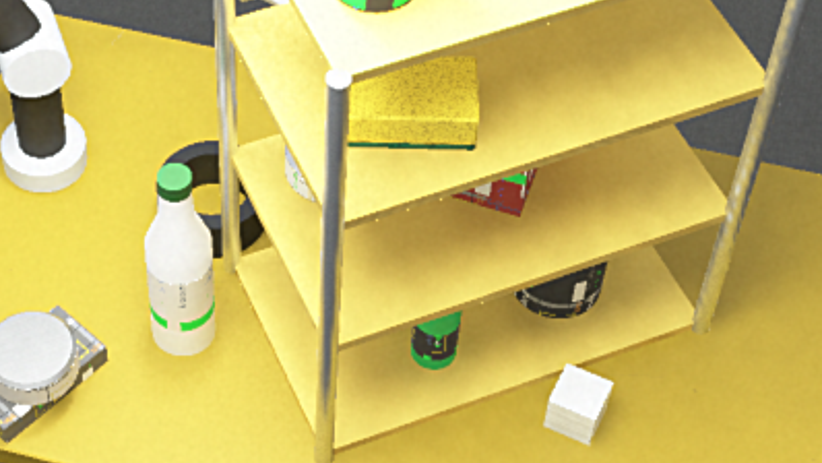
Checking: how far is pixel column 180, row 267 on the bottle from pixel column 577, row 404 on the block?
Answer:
1.2 ft
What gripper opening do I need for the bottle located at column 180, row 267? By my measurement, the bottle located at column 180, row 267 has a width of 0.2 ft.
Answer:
0.2 ft
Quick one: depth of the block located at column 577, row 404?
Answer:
6 ft
